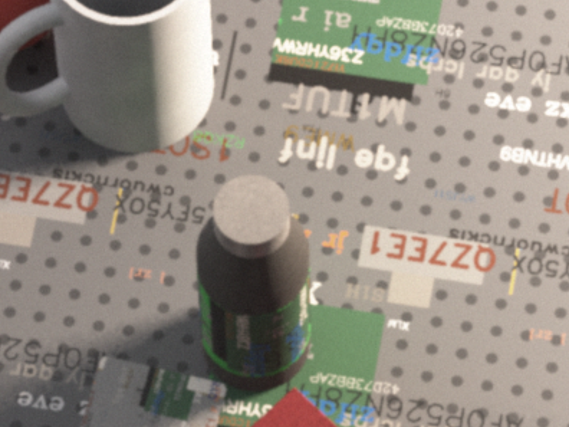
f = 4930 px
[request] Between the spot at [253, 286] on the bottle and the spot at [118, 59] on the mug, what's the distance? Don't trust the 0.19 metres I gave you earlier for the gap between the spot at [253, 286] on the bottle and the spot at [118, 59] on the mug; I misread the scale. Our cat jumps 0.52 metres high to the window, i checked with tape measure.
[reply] That's roughly 0.12 metres.
